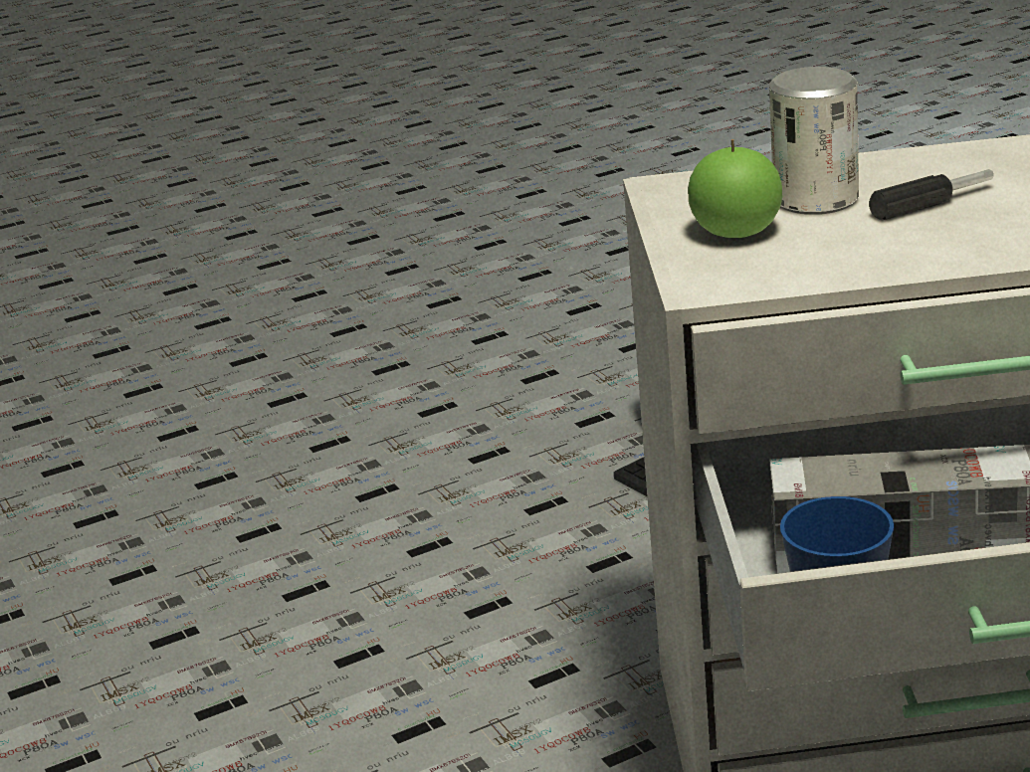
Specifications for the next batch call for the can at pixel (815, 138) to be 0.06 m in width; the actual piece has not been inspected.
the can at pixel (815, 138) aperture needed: 0.07 m.
